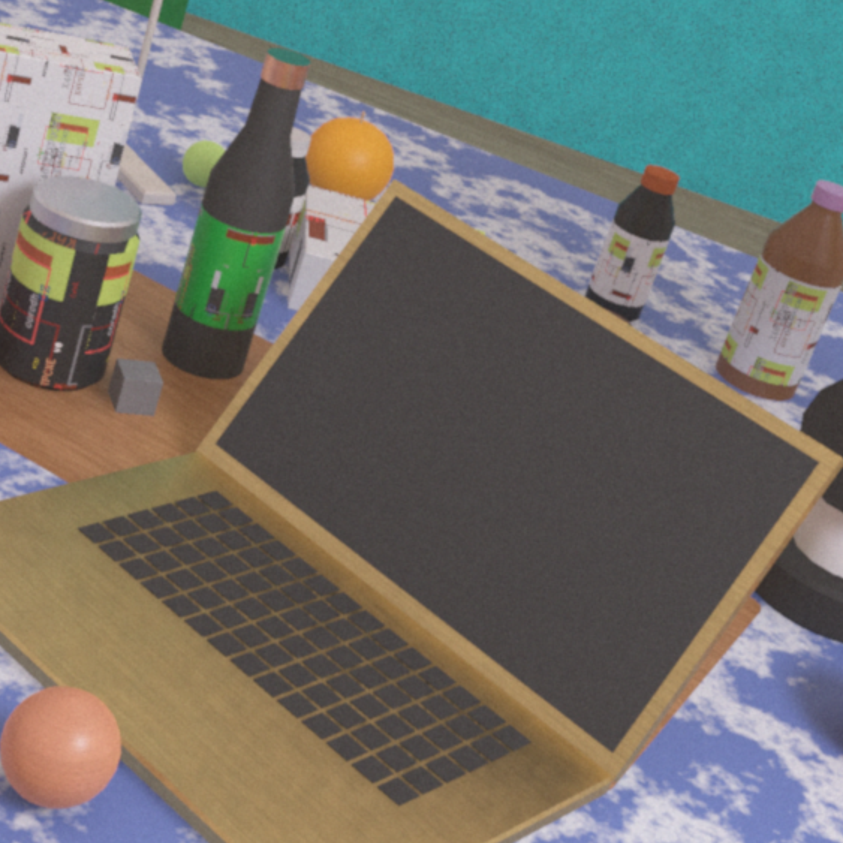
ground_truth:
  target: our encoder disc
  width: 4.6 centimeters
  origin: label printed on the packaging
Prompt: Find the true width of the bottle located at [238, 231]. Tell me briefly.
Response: About 5.7 centimeters across.

